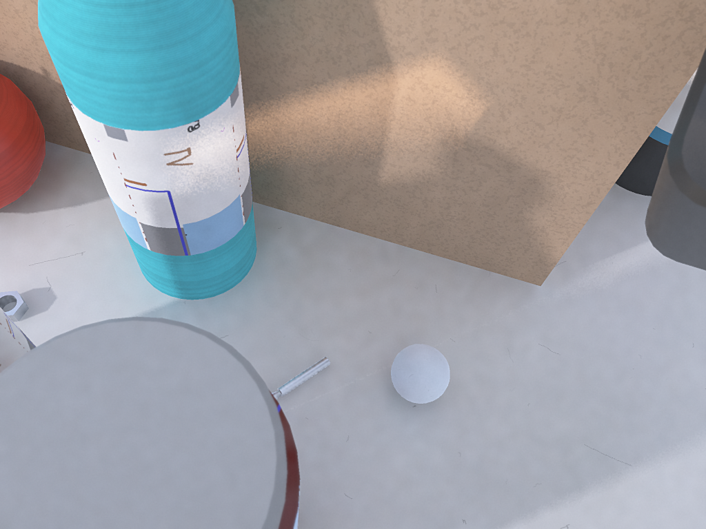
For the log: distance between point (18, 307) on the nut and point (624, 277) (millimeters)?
305 mm
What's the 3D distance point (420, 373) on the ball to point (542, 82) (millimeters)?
125 mm
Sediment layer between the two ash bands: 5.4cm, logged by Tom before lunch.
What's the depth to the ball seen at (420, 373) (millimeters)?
250 mm
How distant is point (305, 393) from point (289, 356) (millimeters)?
20 mm
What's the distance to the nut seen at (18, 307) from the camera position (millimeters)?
269 mm
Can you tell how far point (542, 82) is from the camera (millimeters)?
210 mm
